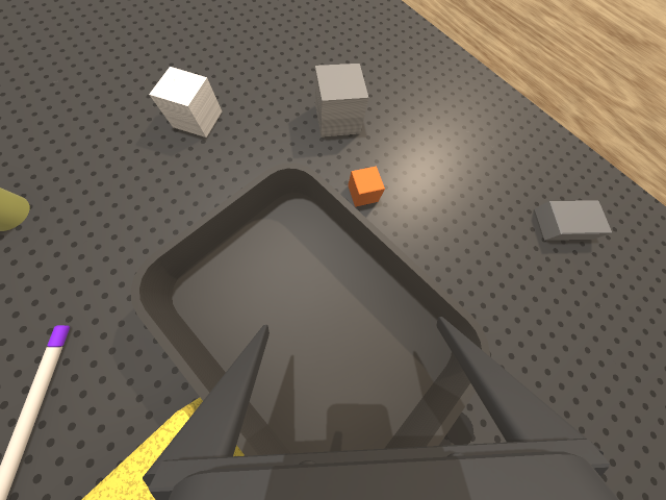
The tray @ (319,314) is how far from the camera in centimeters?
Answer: 18.5 centimetres
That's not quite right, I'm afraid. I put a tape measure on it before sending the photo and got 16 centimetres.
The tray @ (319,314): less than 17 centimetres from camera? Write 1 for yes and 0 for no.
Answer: 1
